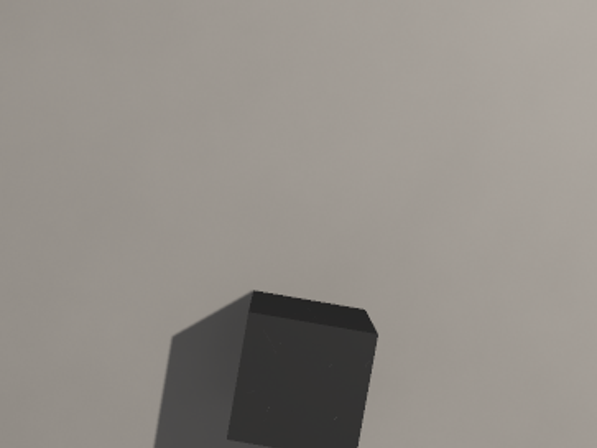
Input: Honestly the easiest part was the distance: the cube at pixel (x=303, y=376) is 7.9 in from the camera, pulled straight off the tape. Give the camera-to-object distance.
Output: 7.9 in.
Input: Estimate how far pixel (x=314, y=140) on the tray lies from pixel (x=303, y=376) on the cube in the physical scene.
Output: 2.7 in.
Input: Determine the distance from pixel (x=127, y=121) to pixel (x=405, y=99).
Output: 3.1 in.
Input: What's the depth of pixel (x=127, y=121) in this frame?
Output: 8.9 in.
